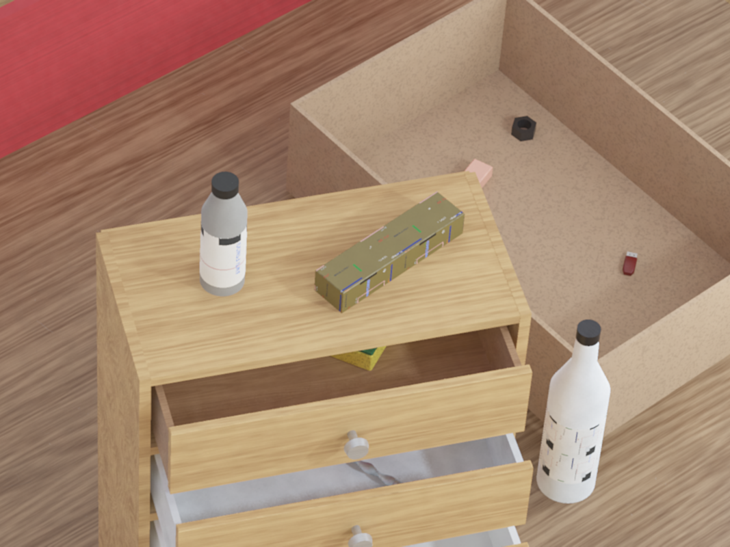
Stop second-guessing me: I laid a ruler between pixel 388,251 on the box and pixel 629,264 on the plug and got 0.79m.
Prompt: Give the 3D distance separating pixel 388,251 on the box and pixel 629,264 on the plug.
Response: 0.79m

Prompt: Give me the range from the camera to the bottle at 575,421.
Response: 3.66m

